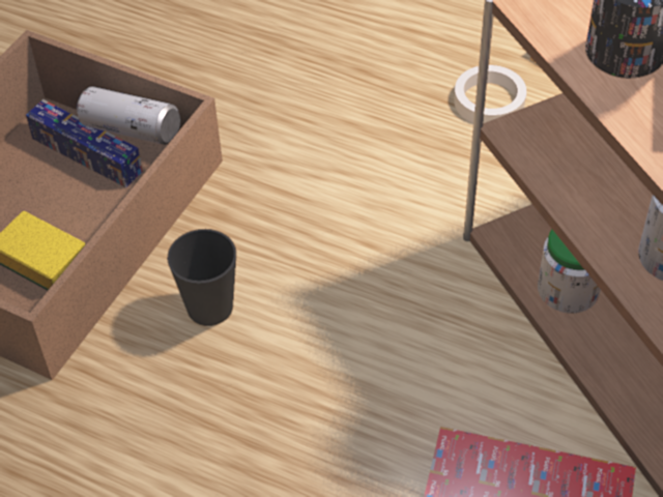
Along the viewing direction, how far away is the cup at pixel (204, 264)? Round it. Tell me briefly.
About 1.6 m.
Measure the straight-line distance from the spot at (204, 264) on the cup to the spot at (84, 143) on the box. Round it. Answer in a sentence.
The distance is about 0.3 m.
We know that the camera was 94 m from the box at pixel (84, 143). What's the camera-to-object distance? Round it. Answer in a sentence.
It looks closer to 1.7 m, so I'd double-check that 94 m.
